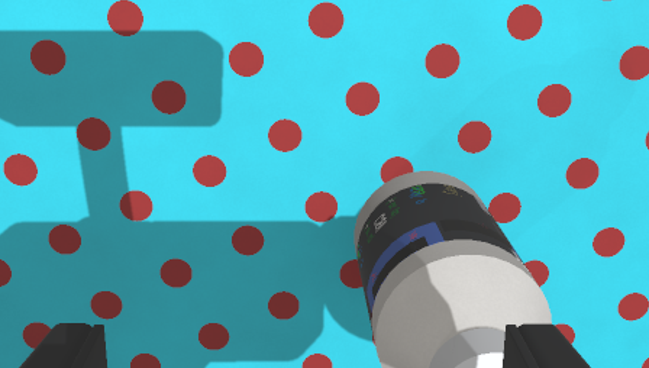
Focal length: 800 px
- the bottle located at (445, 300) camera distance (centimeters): 23.5
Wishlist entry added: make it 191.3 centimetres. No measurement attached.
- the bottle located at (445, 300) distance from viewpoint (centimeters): 23.5
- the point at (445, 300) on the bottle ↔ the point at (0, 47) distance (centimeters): 18.6
